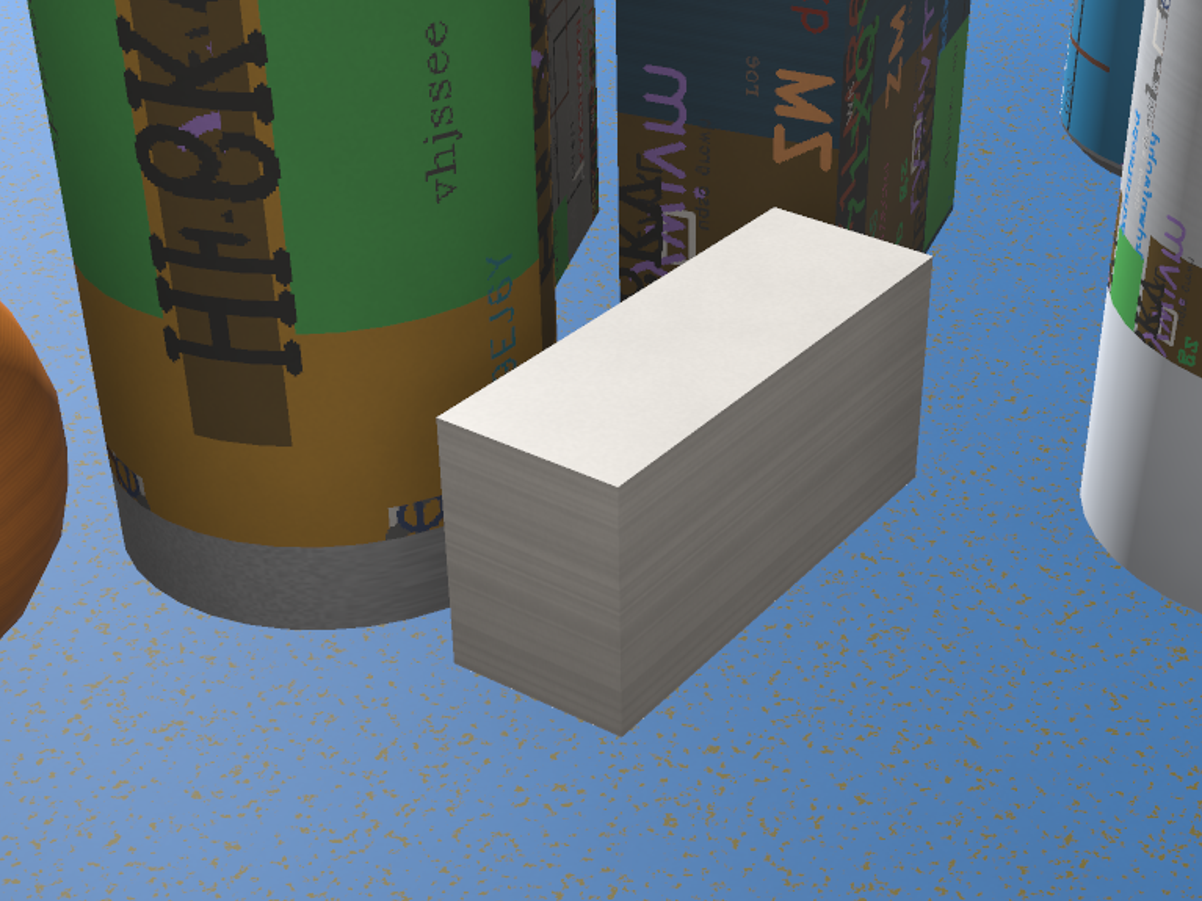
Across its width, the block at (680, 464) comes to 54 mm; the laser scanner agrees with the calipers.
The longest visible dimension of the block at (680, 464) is 97 mm.
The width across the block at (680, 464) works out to 54 mm.
